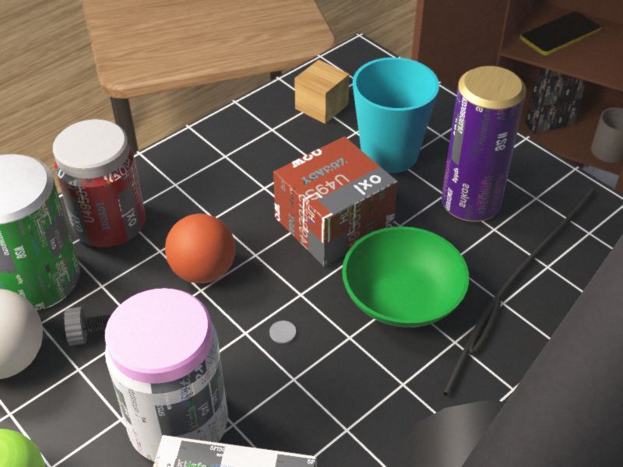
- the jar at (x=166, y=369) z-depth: 53.3 cm
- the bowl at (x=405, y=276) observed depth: 72.8 cm
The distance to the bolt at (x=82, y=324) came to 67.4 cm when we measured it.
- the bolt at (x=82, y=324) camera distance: 67.4 cm
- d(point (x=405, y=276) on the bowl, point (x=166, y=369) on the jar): 25.9 cm
